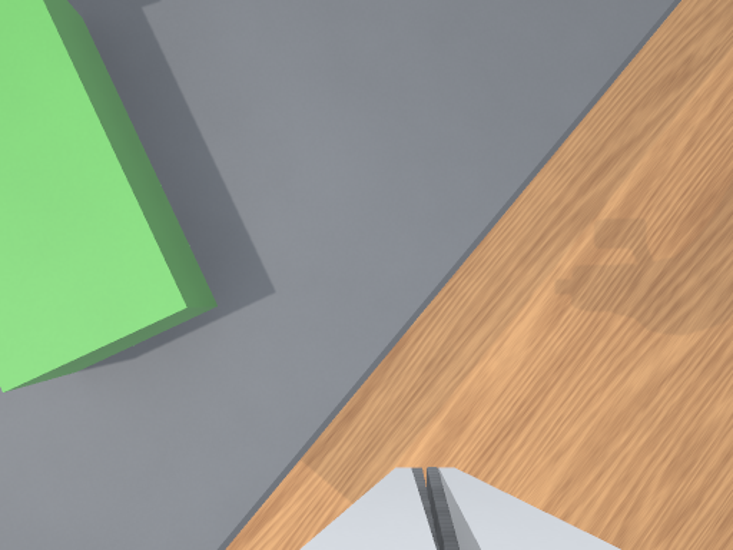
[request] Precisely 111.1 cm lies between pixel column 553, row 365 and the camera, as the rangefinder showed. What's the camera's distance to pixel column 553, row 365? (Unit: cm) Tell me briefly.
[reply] From what you told me, 111.1 cm.
